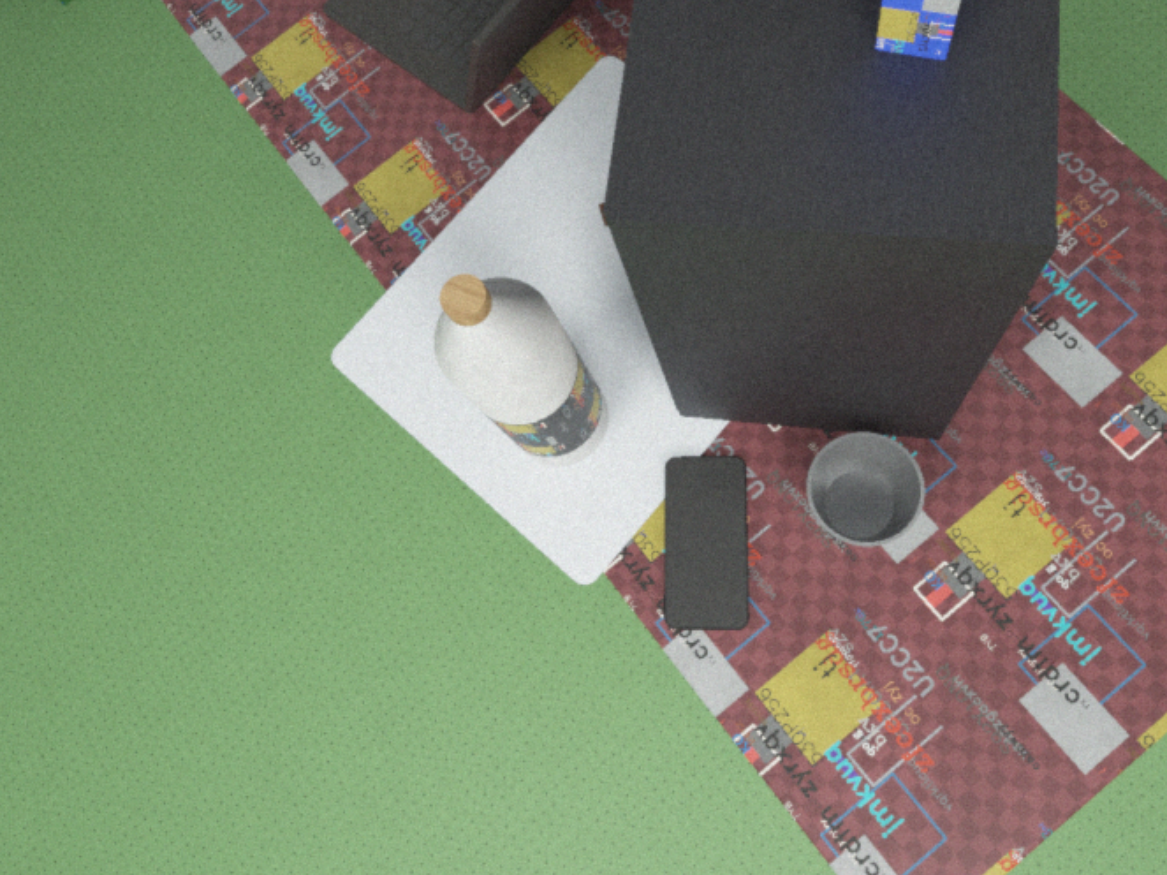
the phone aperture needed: 7 centimeters
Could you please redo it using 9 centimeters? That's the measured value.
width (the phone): 9 centimeters
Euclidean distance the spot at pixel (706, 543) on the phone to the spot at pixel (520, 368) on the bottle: 35.5 centimeters
